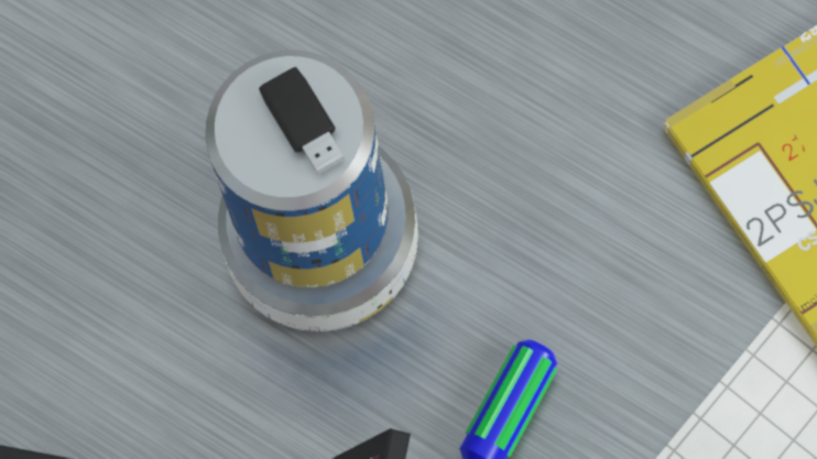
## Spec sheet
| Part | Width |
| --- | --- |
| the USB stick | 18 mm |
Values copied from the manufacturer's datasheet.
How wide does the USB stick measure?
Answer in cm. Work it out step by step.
Physical size ≈ 1.8 cm (your figure)
Answer: 1.8 cm
